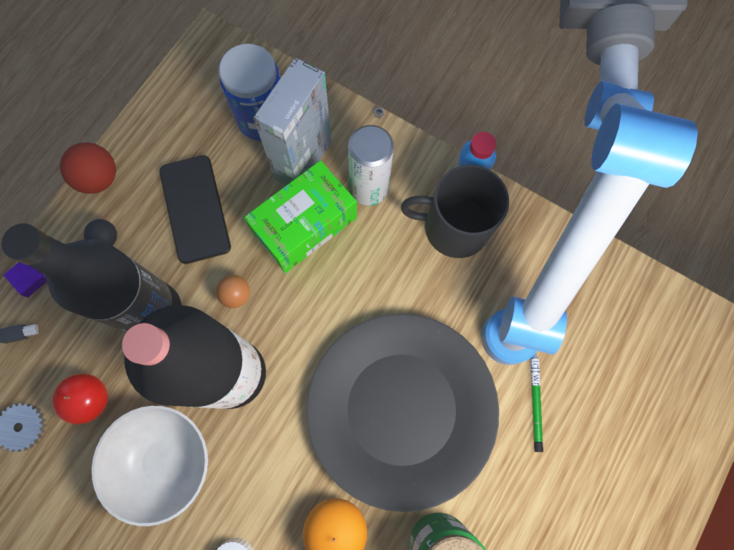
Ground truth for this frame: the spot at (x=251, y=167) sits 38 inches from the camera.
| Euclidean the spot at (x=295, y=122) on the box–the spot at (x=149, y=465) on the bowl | 21.2 inches. |
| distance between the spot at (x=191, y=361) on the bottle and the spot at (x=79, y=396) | 13.5 inches. |
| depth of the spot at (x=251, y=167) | 38 inches. |
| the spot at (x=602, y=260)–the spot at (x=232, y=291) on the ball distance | 23.3 inches. |
